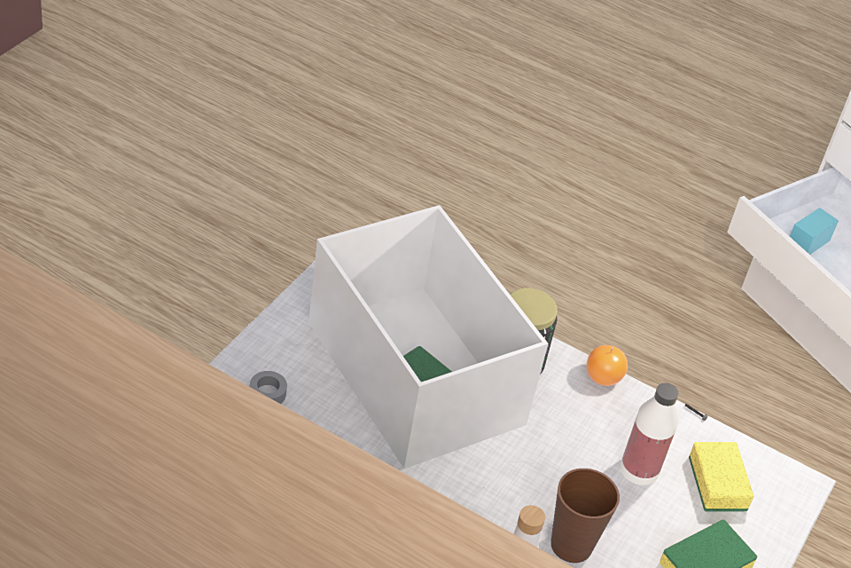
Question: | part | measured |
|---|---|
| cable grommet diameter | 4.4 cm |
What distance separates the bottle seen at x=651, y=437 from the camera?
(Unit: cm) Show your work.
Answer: Actual size: about 5.3 cm
Opposite edges: (633, 427), (671, 440)
Size in the image = sqrt((671 - 633)^2 + (440 - 427)^2) = 40 px
Focal length: about 1490 px
Depth = focal length * actual size / size in the image = 1490 * 5.3 / 40 = 197.4 cm
